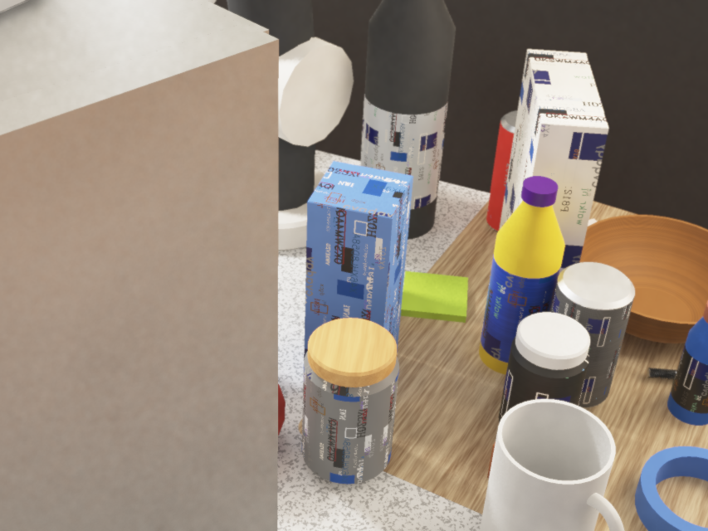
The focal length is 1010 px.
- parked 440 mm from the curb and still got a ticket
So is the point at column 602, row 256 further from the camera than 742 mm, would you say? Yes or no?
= Yes.
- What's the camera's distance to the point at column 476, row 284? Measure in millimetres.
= 1064
